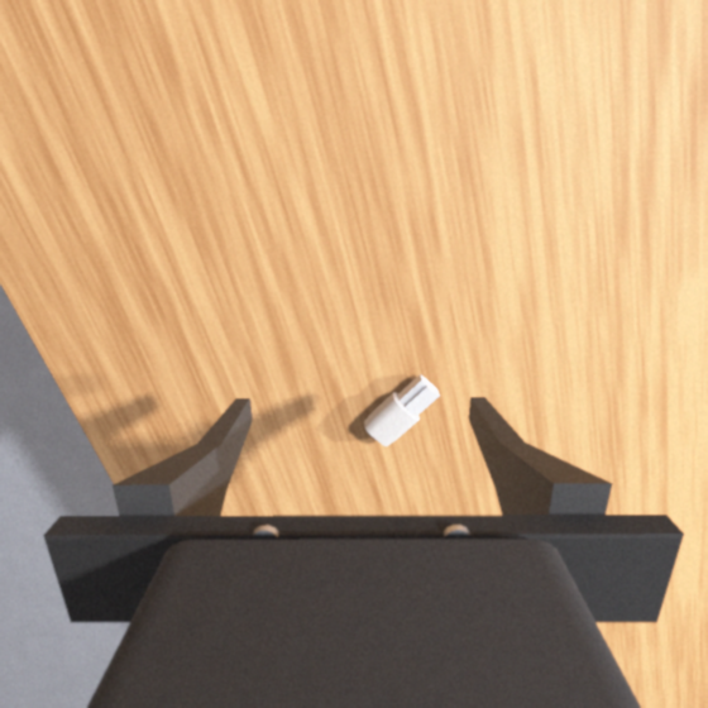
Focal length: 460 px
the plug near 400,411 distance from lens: 0.214 metres
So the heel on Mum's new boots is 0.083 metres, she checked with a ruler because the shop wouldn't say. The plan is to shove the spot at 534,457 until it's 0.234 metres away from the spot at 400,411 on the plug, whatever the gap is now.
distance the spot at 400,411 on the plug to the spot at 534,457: 0.113 metres
